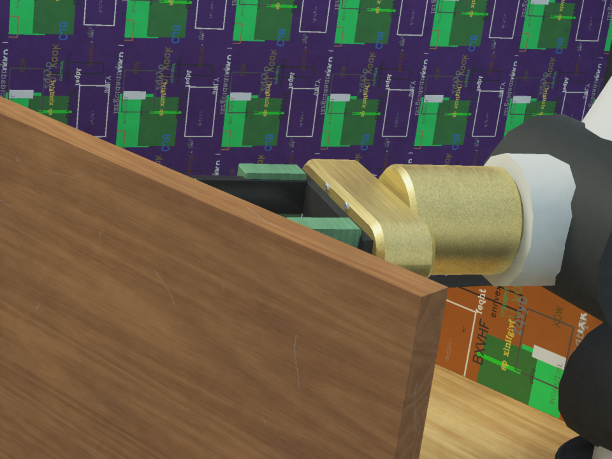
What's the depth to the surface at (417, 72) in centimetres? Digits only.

108.5

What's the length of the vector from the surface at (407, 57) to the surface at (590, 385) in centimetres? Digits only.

30.1

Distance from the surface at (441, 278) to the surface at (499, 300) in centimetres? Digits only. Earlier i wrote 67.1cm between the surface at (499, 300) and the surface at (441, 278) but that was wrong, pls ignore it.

16.5

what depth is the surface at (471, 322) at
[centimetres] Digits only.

134.1

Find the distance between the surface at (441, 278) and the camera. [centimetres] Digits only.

116.7

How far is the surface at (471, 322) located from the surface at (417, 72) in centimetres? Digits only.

34

